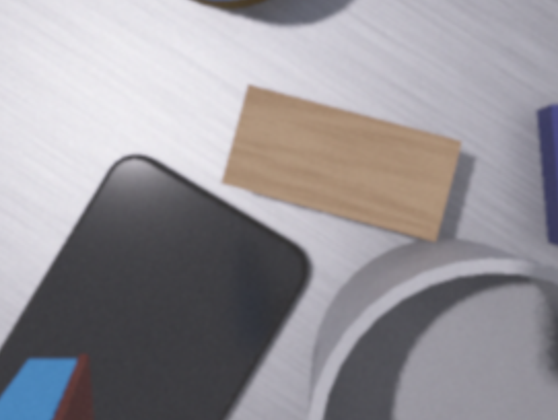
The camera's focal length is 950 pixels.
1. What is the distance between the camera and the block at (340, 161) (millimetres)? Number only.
262
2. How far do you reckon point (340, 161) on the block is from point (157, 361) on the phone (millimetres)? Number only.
85
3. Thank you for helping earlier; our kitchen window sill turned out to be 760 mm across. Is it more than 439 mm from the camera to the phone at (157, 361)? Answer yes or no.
no
